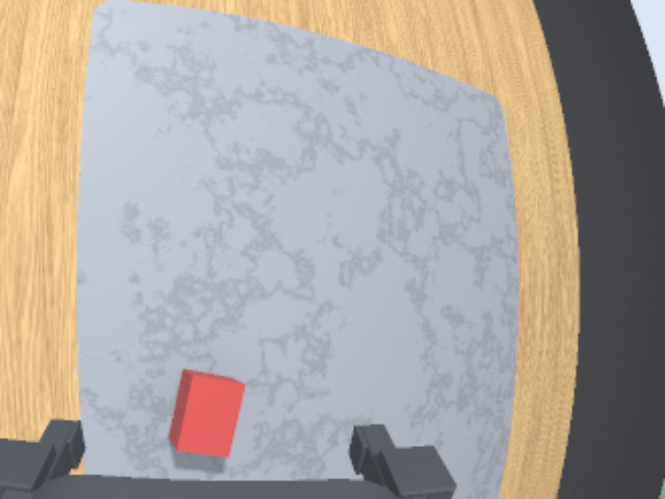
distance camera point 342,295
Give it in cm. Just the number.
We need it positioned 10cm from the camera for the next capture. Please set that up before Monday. 30.3
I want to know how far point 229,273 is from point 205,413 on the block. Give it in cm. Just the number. 8.4
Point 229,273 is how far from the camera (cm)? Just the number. 26.3
